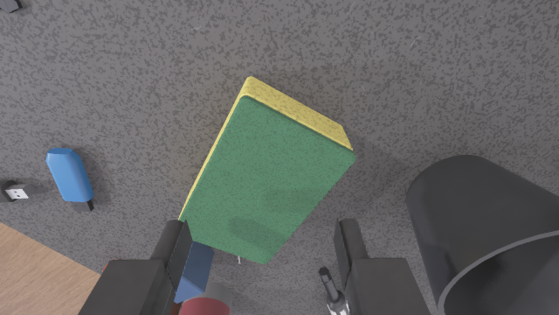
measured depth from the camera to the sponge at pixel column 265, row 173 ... 0.142 m
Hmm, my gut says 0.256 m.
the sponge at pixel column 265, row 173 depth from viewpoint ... 0.142 m
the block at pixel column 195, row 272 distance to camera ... 0.201 m
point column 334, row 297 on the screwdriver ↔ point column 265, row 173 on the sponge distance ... 0.169 m
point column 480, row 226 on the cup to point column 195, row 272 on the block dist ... 0.184 m
